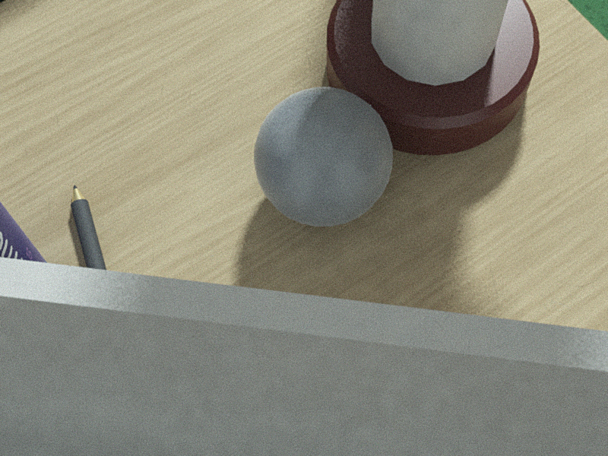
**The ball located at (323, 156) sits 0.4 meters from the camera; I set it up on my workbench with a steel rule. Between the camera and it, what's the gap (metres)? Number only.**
0.4

